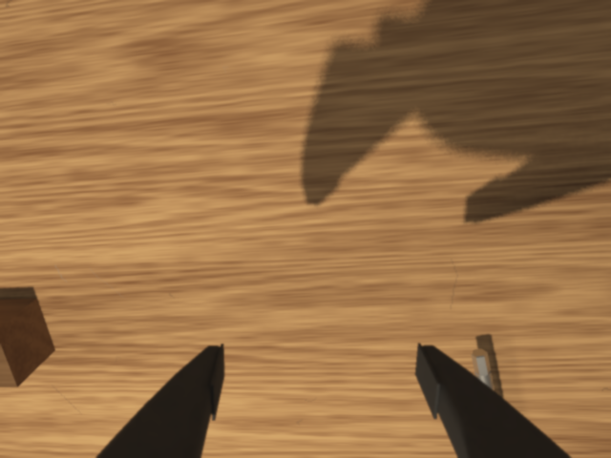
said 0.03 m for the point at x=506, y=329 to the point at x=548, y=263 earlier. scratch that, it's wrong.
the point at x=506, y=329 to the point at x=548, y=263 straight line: 0.036 m
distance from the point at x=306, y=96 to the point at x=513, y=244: 0.106 m
